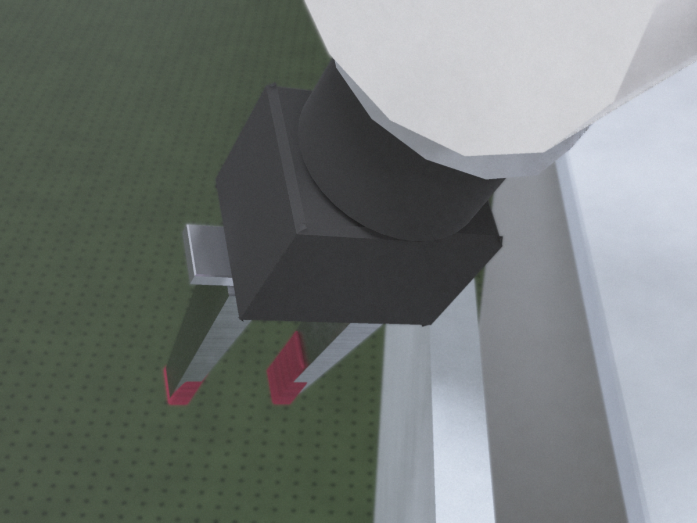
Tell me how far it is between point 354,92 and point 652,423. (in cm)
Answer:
36.1 cm
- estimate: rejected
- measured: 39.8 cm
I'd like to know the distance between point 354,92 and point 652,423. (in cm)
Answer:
39.8 cm
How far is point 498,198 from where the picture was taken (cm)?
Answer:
130.7 cm
